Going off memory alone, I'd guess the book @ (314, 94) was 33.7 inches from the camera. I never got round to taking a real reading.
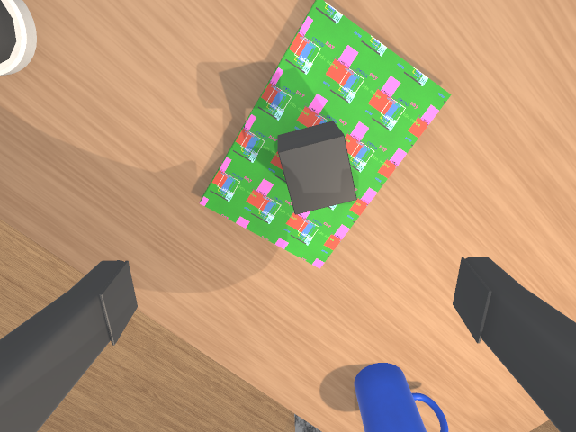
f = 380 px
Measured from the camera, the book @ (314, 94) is 15.5 inches away.
